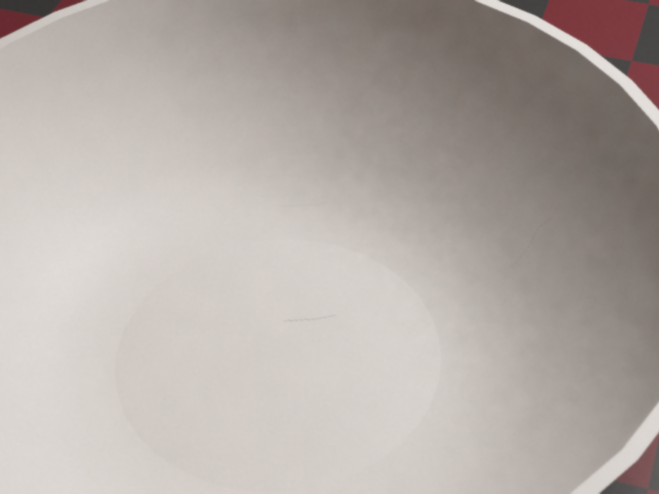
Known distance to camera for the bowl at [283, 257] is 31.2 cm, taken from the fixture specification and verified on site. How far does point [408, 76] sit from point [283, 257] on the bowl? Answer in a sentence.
The direct distance between point [283, 257] on the bowl and point [408, 76] works out to 5.3 cm.
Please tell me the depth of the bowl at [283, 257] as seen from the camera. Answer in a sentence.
The distance from the camera to the bowl at [283, 257] is 31.2 cm.
